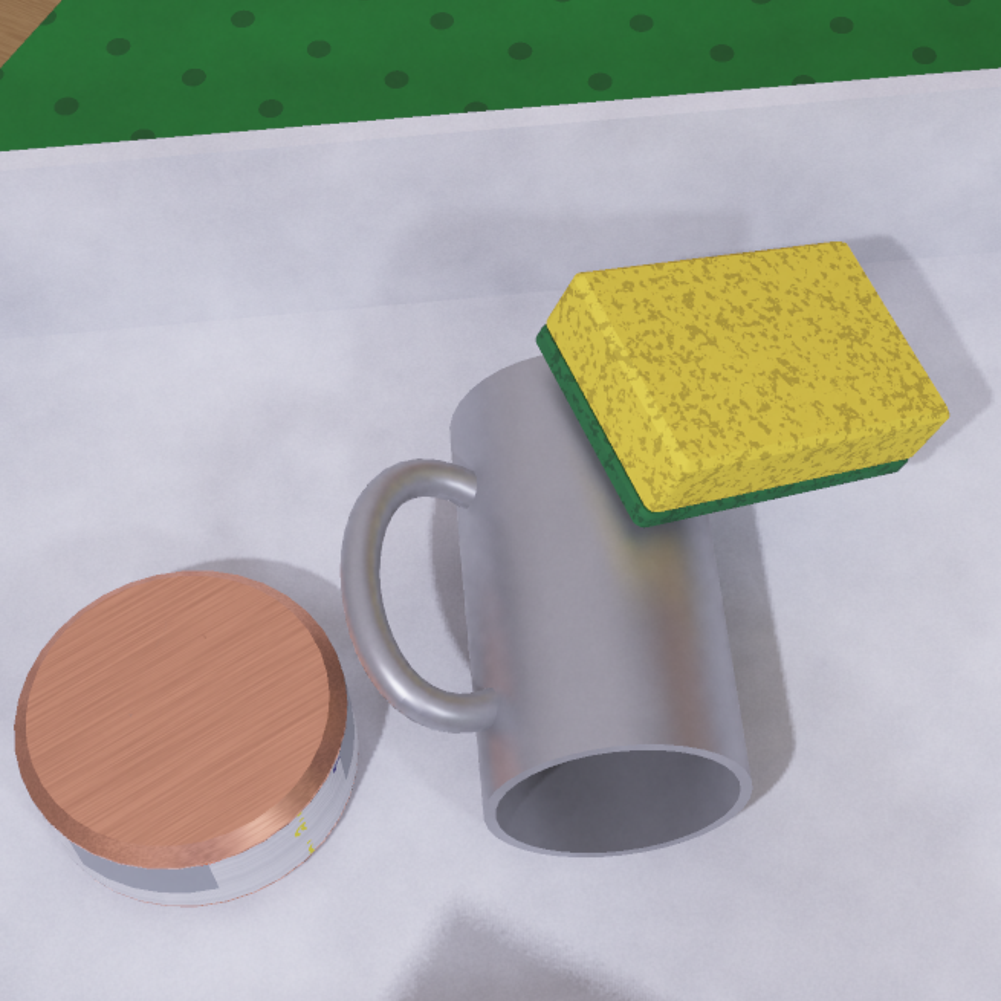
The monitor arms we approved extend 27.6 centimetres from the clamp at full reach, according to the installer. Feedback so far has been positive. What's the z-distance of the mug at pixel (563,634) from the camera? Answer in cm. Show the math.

Real span ≈ 11.9 cm
Edges: (430, 461), (720, 824)
Span in pixels = √((720 - 430)² + (824 - 461)²) = 465 px
Focal length ≈ 1930 px
Depth = focal length × real span / span in pixels = 1930 × 11.9 / 465 = 49.4 cm
